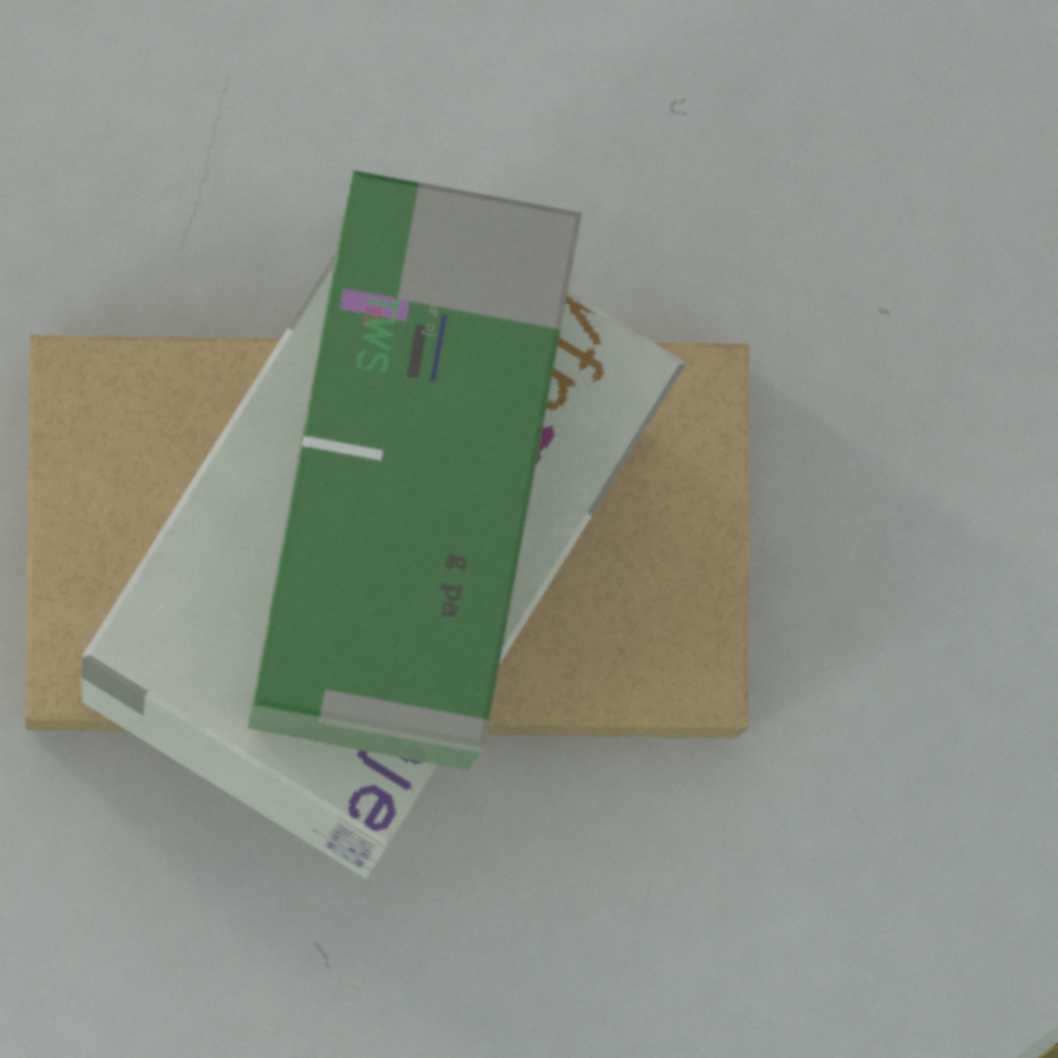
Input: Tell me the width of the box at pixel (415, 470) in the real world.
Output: About 2.9 cm across.
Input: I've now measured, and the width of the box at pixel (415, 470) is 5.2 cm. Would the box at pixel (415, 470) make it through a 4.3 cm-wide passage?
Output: No.
